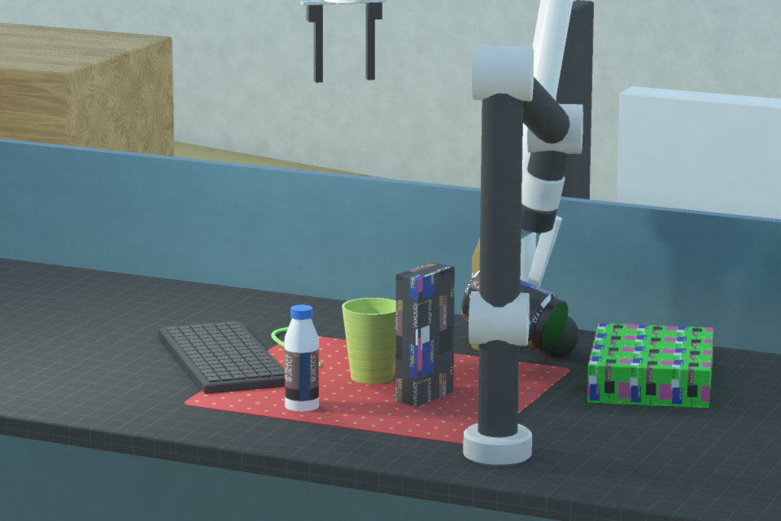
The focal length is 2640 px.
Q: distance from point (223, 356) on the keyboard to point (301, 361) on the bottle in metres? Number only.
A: 0.24
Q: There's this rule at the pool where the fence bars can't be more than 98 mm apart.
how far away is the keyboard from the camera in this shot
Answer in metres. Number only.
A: 3.9
